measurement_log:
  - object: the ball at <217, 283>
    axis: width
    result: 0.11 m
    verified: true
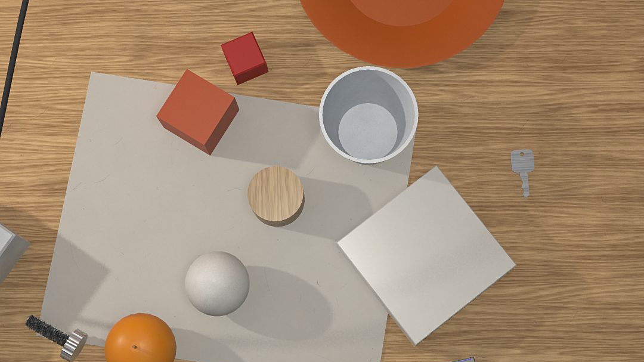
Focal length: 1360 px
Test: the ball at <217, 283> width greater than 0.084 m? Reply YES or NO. YES
